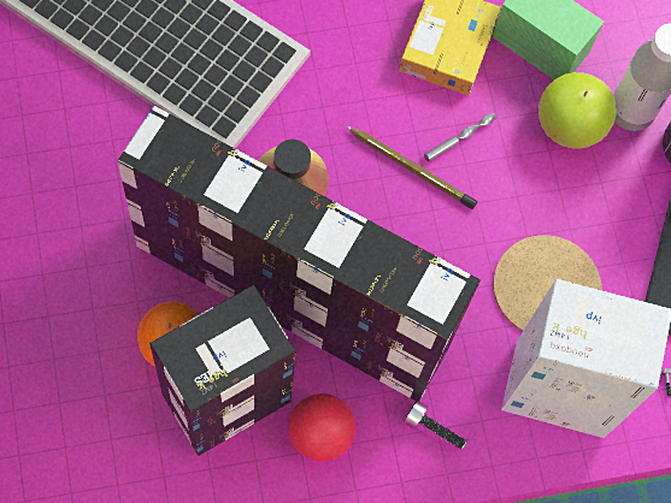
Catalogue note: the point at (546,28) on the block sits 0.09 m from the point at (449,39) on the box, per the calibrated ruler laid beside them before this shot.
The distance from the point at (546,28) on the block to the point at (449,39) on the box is 0.09 m.
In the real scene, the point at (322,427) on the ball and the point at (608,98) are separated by 0.4 m, point to point.
